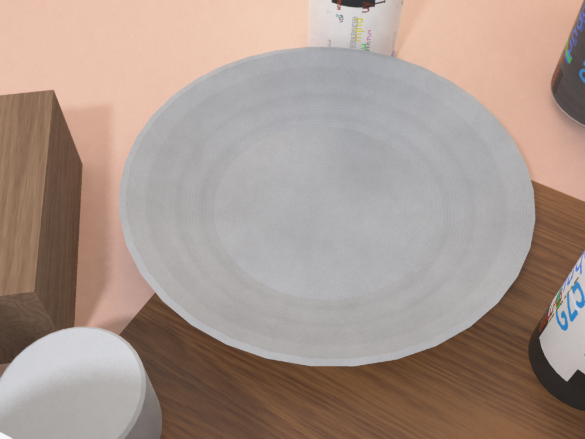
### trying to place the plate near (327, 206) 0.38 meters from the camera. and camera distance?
approx. 0.31 meters

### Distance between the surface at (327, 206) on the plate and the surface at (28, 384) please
approx. 0.15 meters

